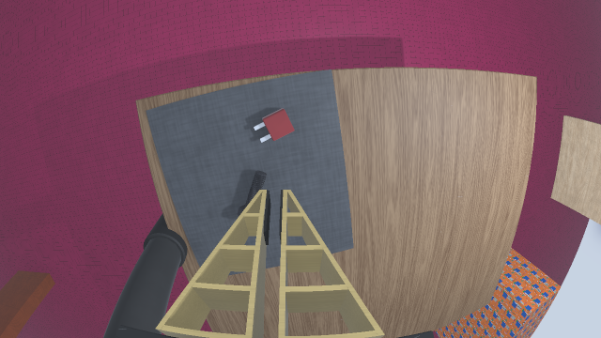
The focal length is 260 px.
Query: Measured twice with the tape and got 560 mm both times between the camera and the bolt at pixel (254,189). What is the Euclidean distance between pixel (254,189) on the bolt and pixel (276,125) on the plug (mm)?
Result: Roughly 145 mm
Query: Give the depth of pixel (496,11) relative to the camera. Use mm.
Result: Roughly 1460 mm
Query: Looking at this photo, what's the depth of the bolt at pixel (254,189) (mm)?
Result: 560 mm
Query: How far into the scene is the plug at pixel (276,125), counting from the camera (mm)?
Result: Roughly 523 mm
